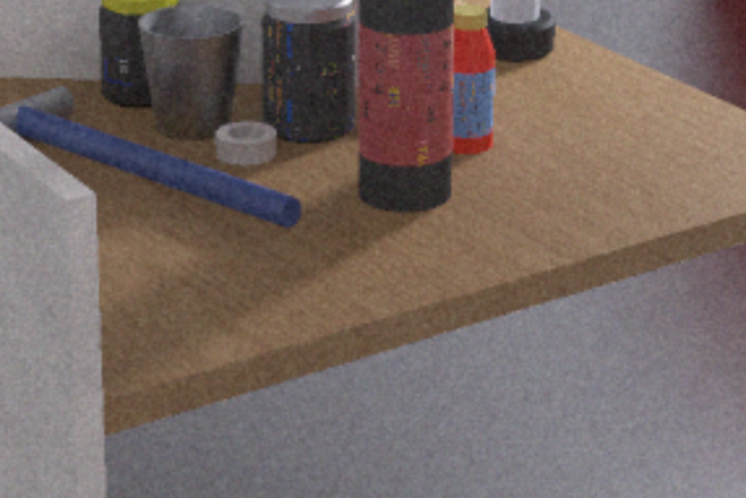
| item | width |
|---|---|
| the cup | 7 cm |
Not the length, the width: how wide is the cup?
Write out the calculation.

Real size ≈ 7.0 cm (given)
So the width is 7.0 cm.
